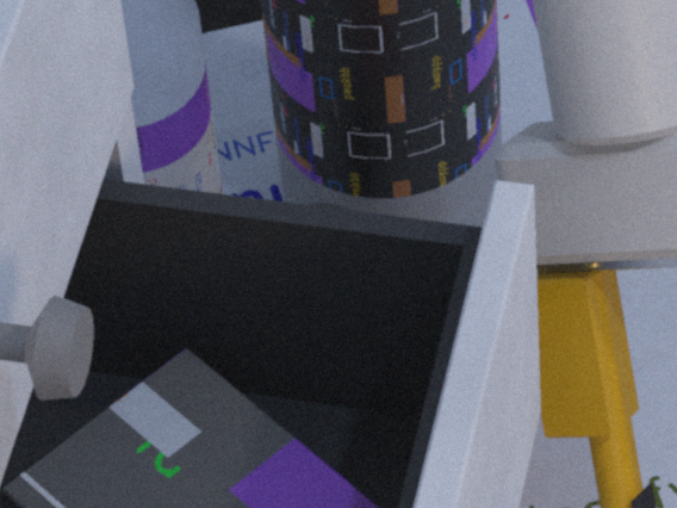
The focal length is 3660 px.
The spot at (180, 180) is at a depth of 1.353 m.
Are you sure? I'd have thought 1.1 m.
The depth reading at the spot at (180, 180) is 1.353 m.
